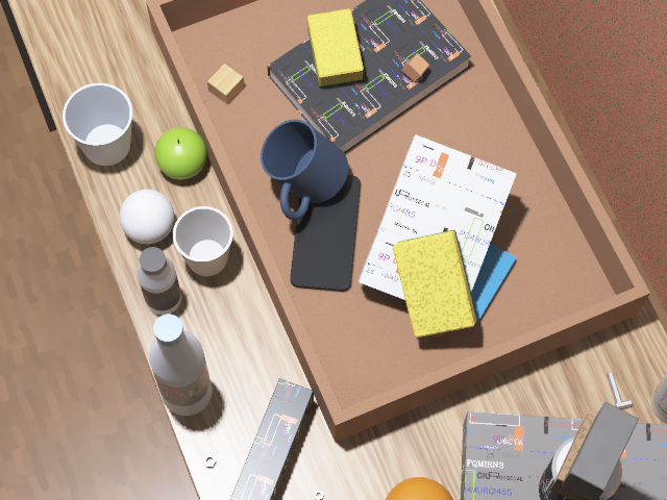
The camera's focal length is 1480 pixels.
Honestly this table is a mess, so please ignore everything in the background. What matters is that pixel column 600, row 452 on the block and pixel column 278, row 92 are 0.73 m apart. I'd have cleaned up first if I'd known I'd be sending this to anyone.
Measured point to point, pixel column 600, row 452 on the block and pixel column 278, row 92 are 0.73 m apart.
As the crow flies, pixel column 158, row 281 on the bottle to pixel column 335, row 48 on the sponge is 0.4 m.
